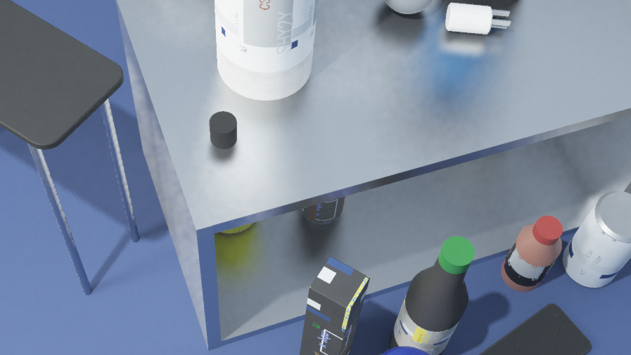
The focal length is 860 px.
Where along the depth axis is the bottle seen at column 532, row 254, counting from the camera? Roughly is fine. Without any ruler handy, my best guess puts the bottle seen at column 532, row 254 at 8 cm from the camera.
94 cm
